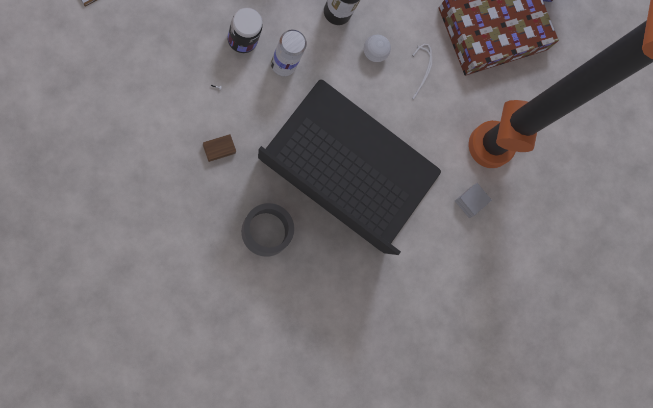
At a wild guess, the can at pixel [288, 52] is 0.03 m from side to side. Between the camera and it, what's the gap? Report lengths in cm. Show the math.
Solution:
Real size ~ 5.0 cm
Edges: (276, 48), (300, 58)
Size in pixels = sqrt((300 - 276)**2 + (58 - 48)**2) = 26 px
Focal length ~ 950 px
Distance from the camera = focal length * real size / size in pixels = 950 * 5.0 / 26 = 182.7 cm
